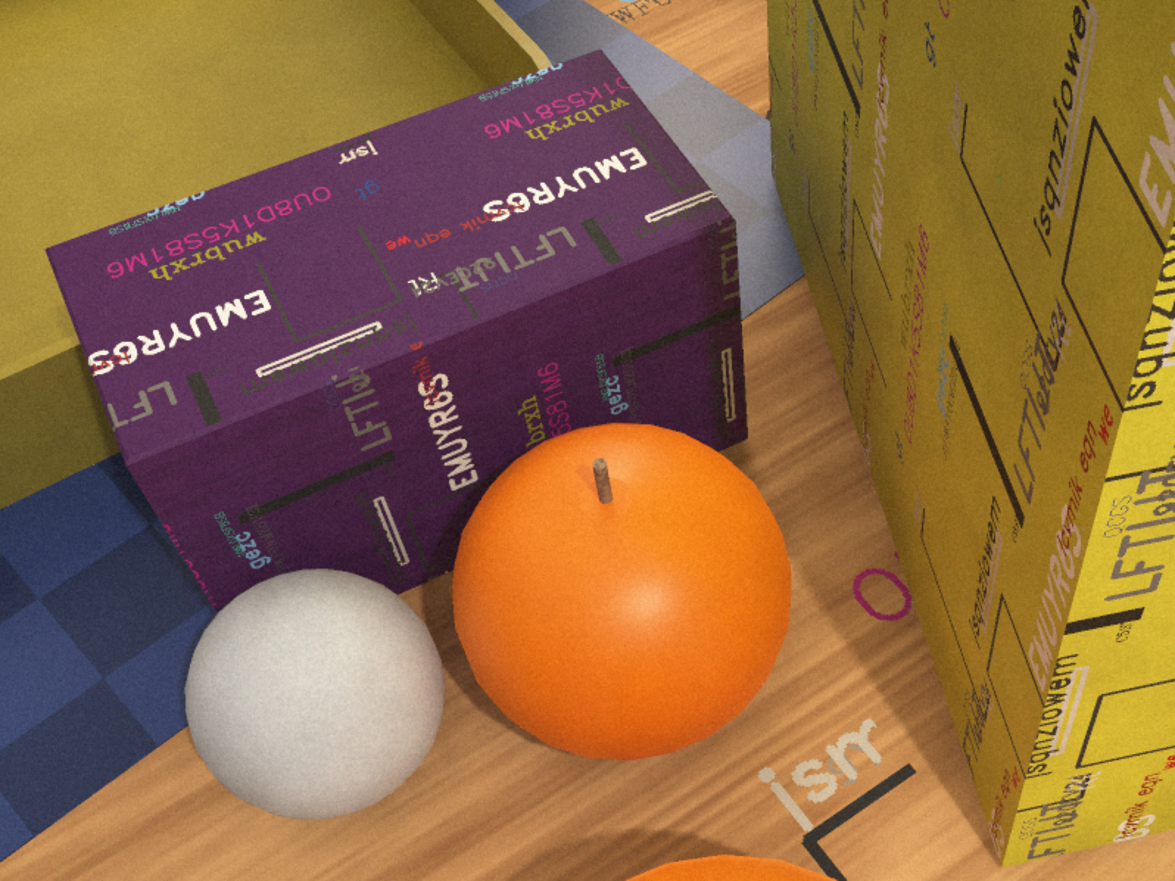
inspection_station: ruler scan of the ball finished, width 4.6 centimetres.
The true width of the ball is 4.6 centimetres.
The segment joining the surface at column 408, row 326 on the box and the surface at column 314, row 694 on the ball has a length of 7 centimetres.
